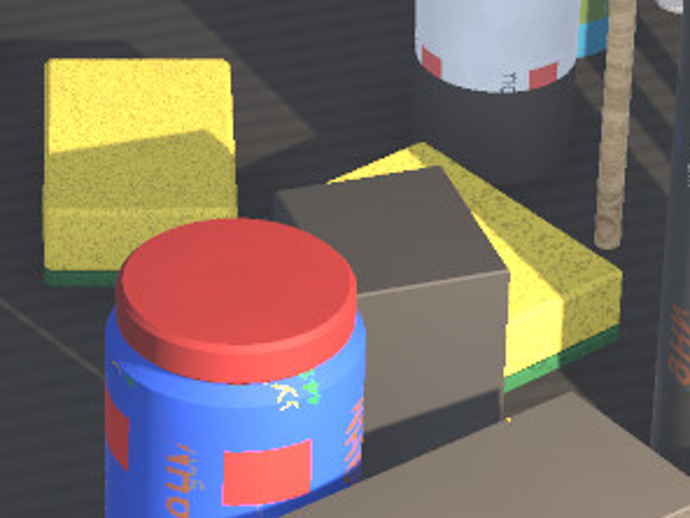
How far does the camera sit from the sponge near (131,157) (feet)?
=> 6.1 ft
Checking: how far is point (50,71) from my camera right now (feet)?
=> 6.2 ft
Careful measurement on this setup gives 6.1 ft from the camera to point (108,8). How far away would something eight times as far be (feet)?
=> 48.8 ft
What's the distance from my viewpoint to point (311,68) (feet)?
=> 6 ft
